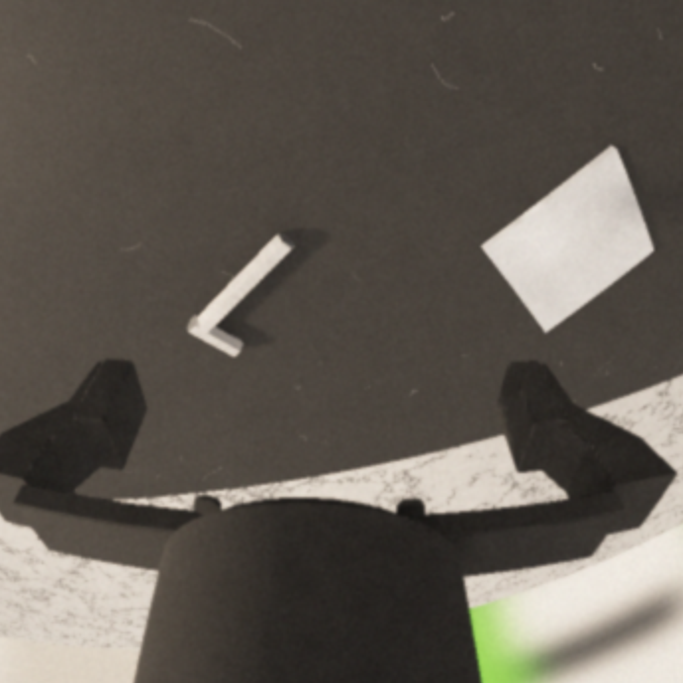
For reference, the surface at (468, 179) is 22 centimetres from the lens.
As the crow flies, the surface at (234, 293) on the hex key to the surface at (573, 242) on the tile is 18.8 centimetres.
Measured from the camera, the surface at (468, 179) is 22 centimetres away.
